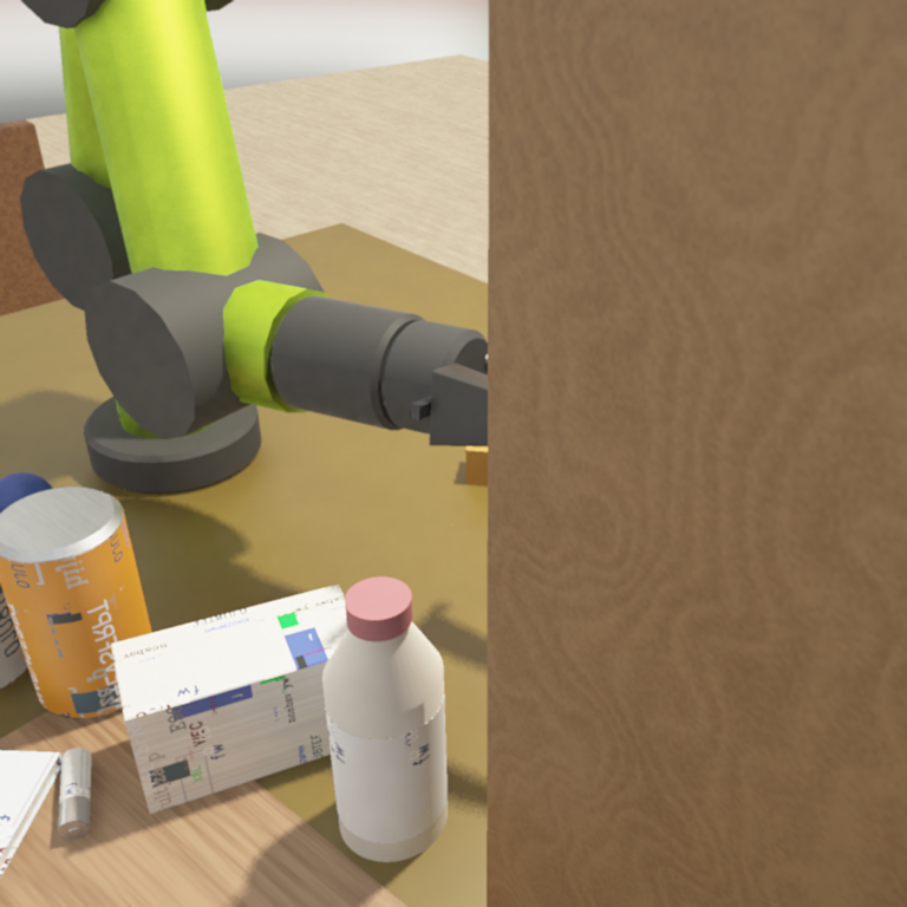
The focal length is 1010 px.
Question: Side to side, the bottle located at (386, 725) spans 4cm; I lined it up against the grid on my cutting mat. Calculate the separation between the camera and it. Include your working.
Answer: Physical size = 4.0 cm, as given
Edge pixels: (327, 721), (444, 717)
Size in the image = √((444 − 327)² + (721 − 717)²) = 117 px
Distance from the camera = focal length × physical size ÷ size in the image = 1010 × 4.0 ÷ 117 = 34.5 cm
